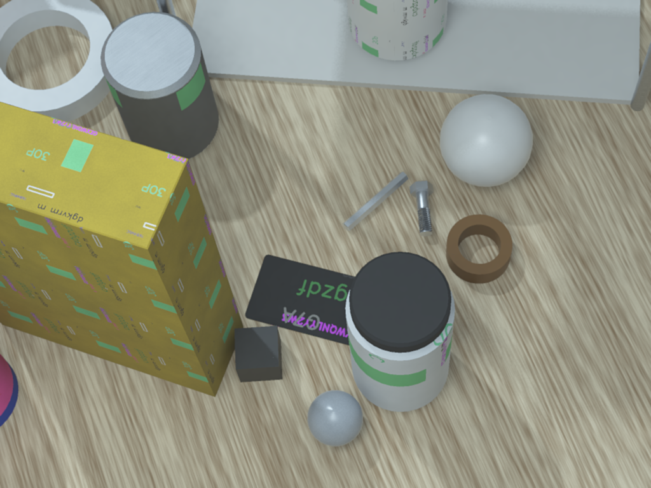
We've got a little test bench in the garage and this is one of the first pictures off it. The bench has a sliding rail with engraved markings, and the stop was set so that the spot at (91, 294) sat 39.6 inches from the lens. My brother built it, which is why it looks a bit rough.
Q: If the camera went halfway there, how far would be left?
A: 19.8 inches
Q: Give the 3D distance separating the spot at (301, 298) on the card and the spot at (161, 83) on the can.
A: ~9.3 inches
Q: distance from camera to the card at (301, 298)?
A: ~47.4 inches
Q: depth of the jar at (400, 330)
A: ~39.4 inches
